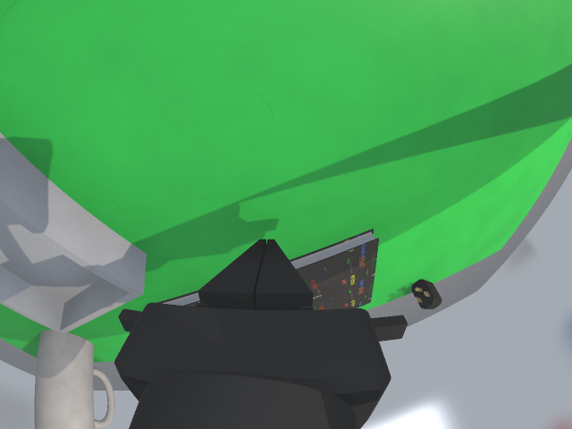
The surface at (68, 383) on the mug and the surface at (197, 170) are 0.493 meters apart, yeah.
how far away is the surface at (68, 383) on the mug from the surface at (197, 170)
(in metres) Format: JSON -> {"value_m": 0.493}
